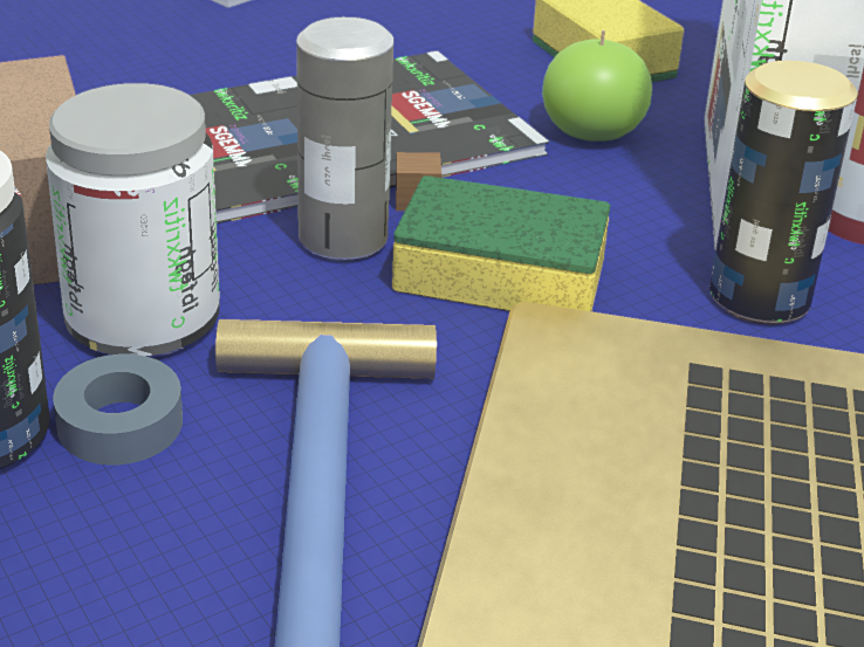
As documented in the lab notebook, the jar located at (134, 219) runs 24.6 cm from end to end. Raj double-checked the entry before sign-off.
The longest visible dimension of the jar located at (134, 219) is 24.6 cm.
